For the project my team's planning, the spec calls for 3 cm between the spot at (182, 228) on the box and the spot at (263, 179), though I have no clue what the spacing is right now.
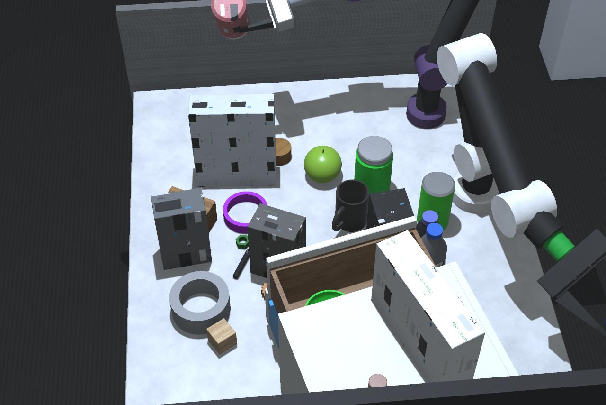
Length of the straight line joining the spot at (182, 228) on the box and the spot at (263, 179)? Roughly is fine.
28 cm
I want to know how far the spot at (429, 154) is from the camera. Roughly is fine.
218 cm
